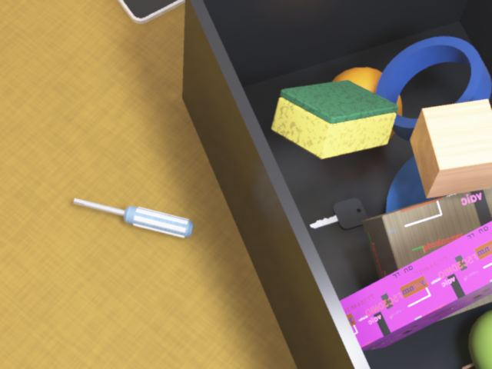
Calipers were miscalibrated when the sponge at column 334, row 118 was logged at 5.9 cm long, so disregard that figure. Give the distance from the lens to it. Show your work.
Real size ≈ 10.6 cm
Endpoints: (271, 128), (397, 110)
Size in pixels = sqrt((397 - 271)^2 + (128 - 110)^2) = 127 px
Focal length ≈ 1070 px
Distance from the camera = focal length * real size / size in pixels = 1070 * 10.6 / 127 = 89.3 cm
